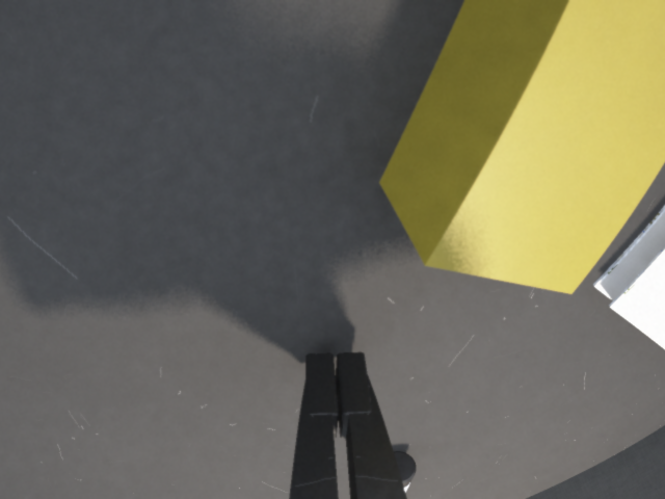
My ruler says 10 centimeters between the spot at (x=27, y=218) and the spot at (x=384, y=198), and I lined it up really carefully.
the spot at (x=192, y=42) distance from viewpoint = 8.3 centimeters
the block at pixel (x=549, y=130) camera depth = 7.5 centimeters
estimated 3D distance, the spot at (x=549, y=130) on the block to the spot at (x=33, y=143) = 11.5 centimeters
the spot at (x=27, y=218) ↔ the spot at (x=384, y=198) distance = 10 centimeters
